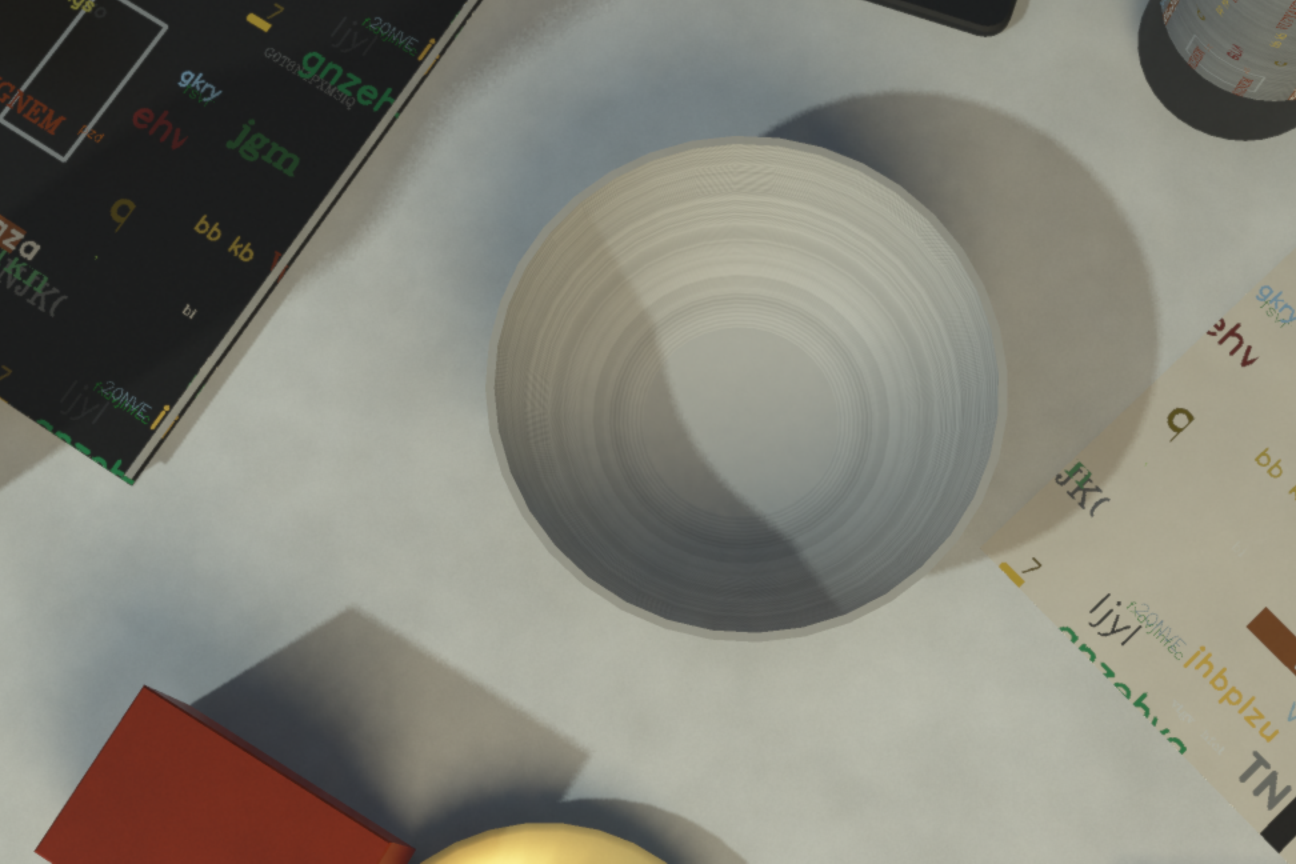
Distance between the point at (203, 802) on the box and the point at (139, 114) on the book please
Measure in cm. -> About 26.4 cm, straight-line.
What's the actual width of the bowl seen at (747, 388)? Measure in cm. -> Just about 17.5 cm.
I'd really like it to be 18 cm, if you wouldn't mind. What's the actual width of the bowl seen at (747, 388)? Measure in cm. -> The bowl seen at (747, 388): about 17.5 cm.
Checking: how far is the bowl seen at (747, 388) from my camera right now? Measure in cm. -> The camera is 75.4 cm from the bowl seen at (747, 388).
